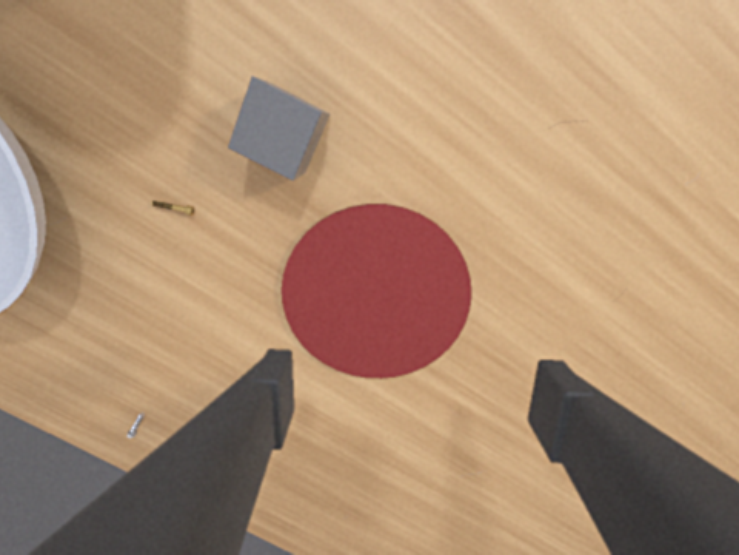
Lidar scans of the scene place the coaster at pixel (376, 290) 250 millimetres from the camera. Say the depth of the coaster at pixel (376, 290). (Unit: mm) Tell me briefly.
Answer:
The stated value is 250 millimetres.
